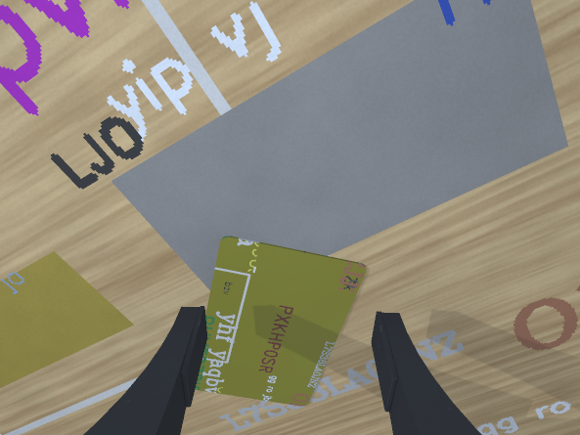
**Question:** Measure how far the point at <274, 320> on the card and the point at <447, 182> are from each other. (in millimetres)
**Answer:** 84 millimetres

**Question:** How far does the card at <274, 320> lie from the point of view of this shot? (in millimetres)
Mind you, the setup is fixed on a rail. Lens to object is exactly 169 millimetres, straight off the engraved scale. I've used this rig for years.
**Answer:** 169 millimetres

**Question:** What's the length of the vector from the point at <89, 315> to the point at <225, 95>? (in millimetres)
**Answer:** 106 millimetres

